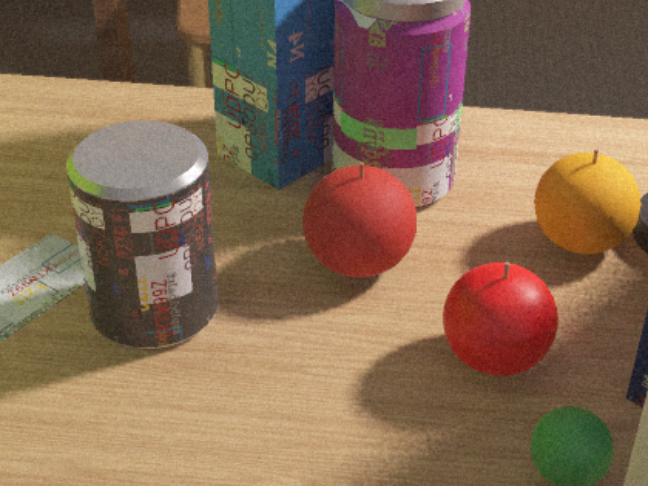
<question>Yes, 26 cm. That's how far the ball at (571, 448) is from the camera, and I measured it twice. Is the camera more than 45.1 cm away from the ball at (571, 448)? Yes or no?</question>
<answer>No</answer>
